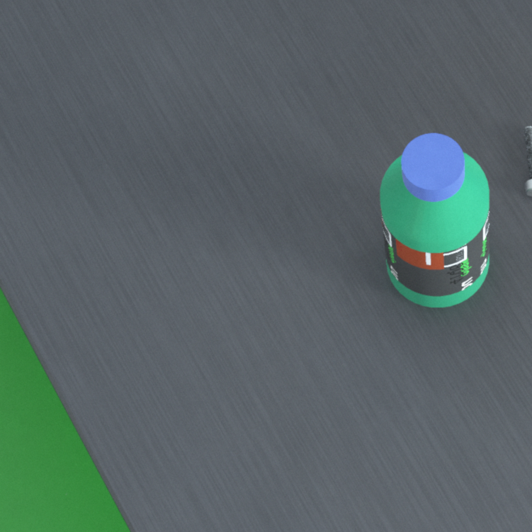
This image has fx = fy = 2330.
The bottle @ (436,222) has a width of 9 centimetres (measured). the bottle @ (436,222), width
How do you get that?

True size = 9.0 cm (your figure)
There's nothing to calculate: the width is 9.0 cm.
